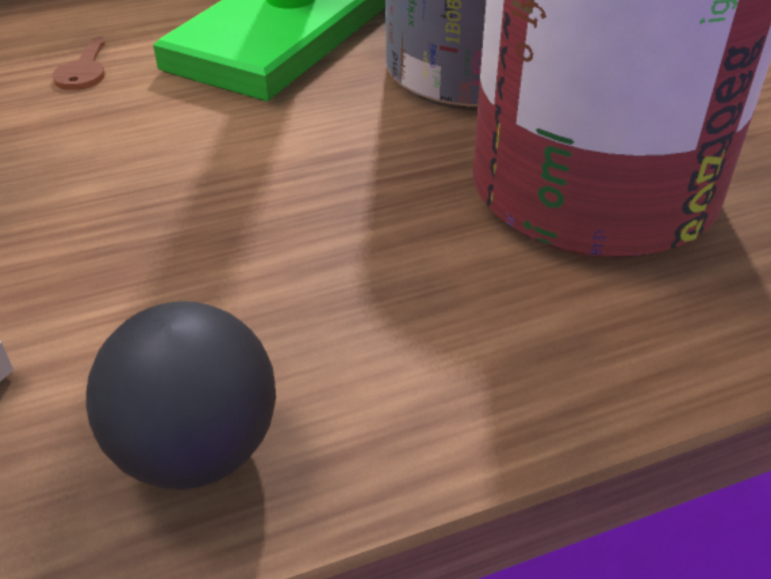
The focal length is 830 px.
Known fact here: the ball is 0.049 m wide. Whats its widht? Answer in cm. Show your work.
Actual span ≈ 4.9 cm (from the question)
No estimate is needed, so the answer is 4.9 cm.
